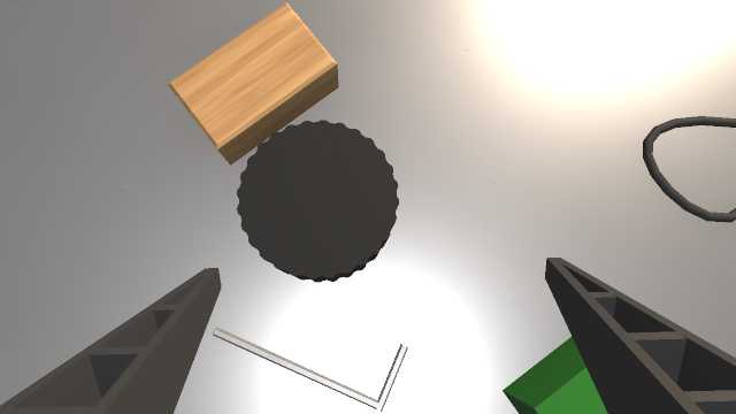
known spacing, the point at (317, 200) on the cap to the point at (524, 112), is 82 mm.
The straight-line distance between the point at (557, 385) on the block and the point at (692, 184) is 91 mm.
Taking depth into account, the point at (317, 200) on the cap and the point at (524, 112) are 82 mm apart.
